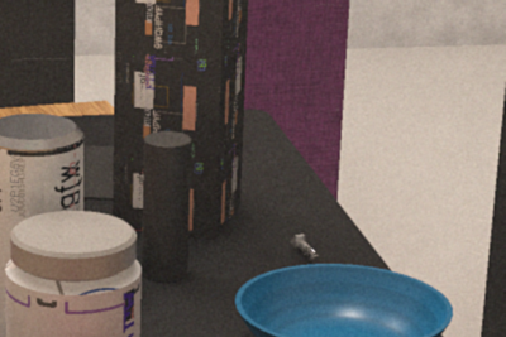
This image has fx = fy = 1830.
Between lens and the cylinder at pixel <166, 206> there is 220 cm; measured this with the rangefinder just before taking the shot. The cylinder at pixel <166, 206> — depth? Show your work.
Distance ≈ 220.0 cm (given)
There's nothing to calculate: the depth is 220.0 cm.
